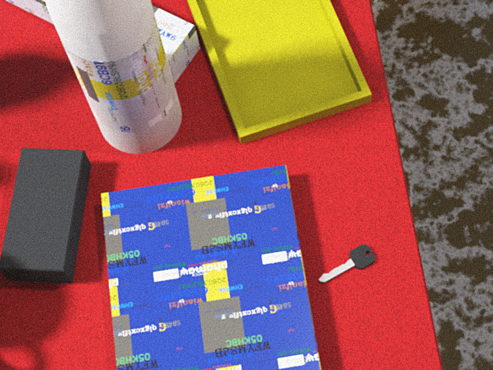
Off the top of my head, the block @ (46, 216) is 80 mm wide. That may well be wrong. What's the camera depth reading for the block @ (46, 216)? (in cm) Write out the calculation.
Actual span ≈ 6.1 cm
Edges: (10, 209), (82, 221)
Span in the image = √((82 − 10)² + (221 − 209)²) = 73 px
Focal length ≈ 1030 px
Depth = focal length × actual span ÷ span in the image = 1030 × 6.1 ÷ 73 = 86.1 cm
